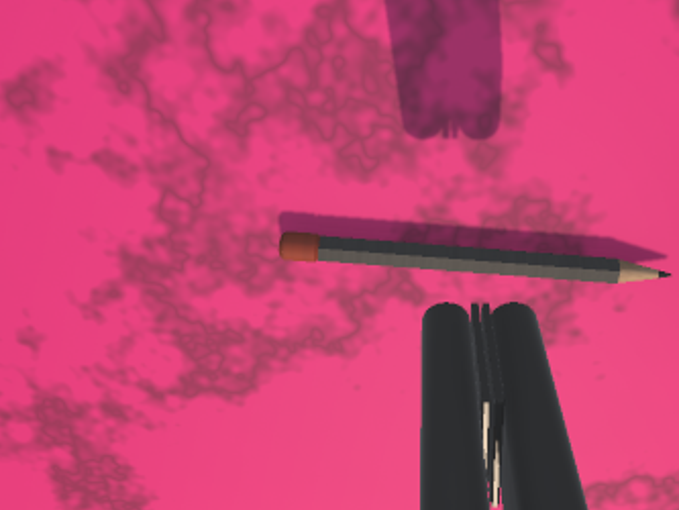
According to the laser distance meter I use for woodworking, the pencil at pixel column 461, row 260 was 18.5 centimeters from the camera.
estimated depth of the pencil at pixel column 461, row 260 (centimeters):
18.5
